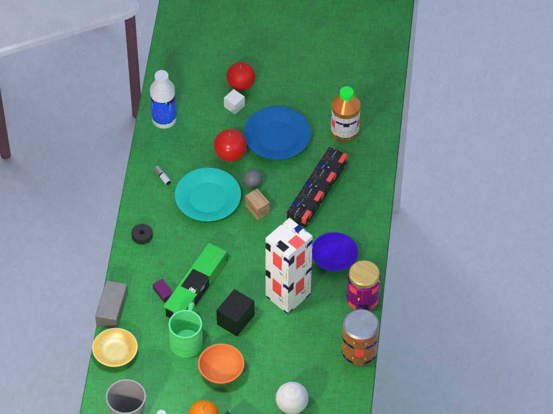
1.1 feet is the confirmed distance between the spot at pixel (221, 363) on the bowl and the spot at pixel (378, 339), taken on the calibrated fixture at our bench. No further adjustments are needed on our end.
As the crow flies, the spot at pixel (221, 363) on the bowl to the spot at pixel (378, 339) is 1.1 feet.
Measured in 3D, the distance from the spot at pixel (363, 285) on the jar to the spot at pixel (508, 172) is 4.9 feet.
